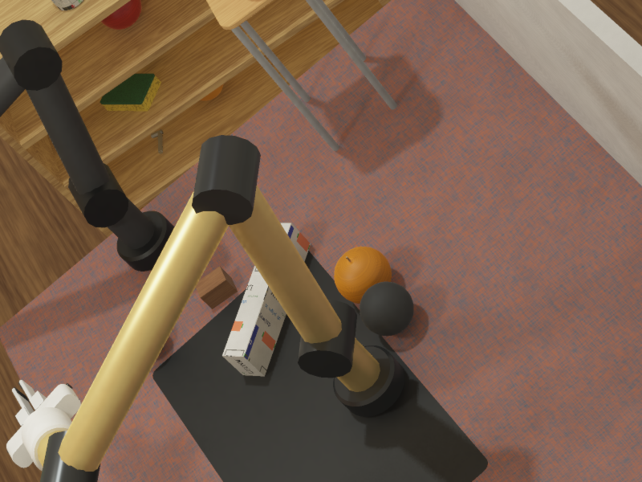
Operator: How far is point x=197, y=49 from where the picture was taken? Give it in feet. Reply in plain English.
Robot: 10.9 feet, roughly.
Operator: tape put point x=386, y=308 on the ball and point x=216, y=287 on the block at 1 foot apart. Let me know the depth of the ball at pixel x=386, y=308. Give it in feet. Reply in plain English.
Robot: 7.4 feet.
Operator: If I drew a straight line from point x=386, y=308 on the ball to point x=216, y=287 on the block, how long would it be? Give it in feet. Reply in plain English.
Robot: Using the given value, 1 foot.
